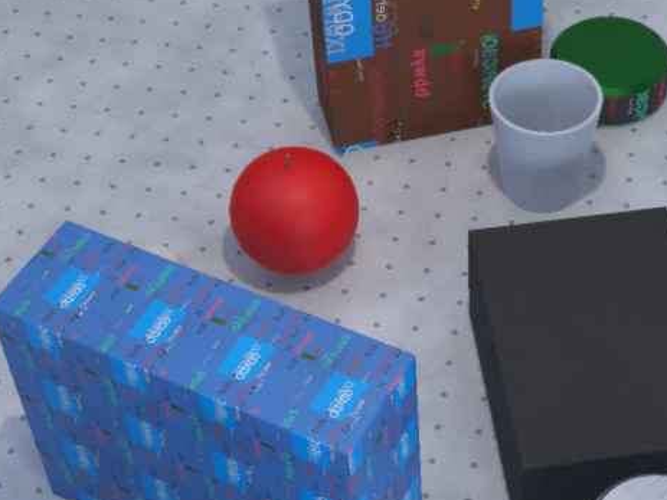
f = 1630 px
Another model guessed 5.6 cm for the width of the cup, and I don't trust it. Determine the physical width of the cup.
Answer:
6.4 cm
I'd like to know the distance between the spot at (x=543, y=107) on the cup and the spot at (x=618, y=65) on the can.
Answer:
7.8 cm
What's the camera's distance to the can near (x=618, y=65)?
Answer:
113.1 cm
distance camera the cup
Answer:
108.7 cm
